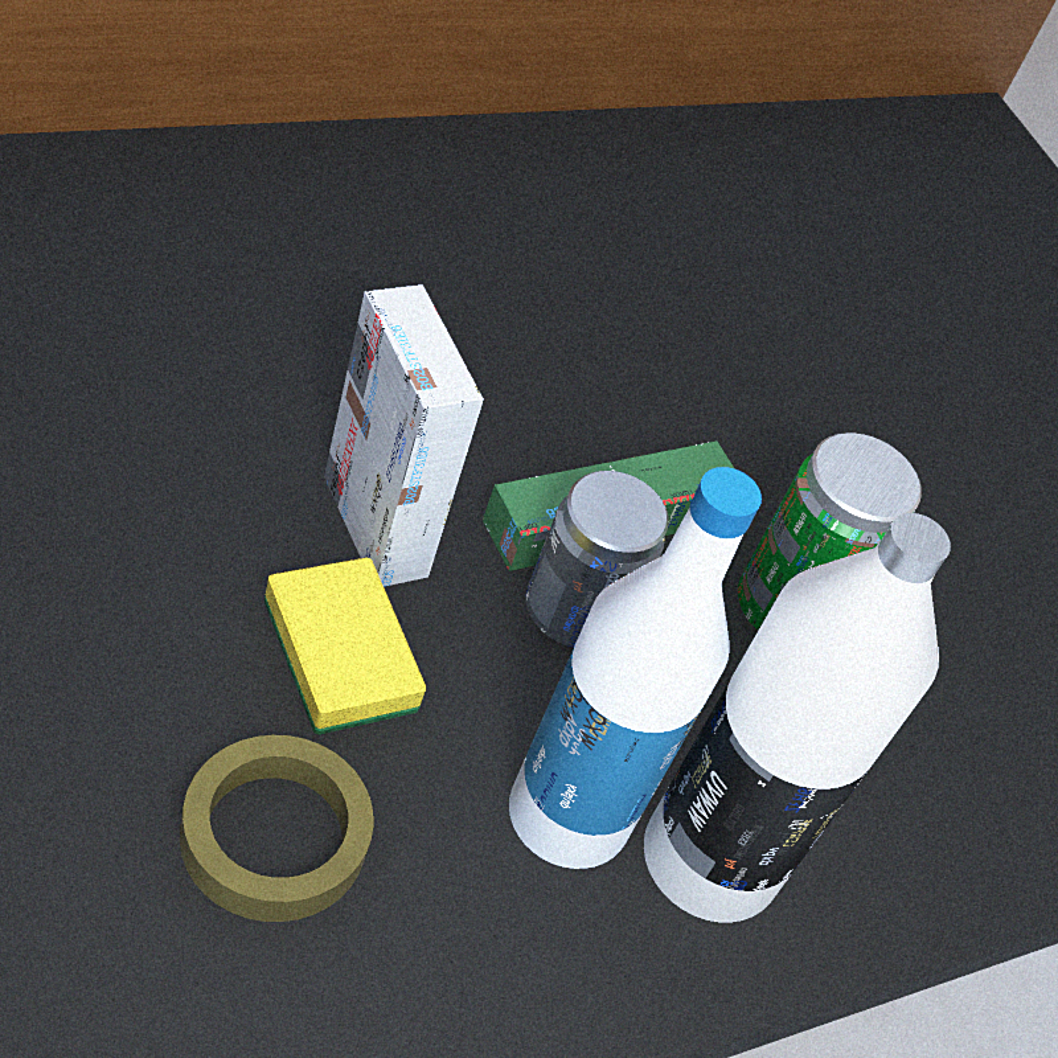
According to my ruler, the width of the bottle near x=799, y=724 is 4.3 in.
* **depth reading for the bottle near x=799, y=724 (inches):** 42.9
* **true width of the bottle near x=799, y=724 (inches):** 4.3
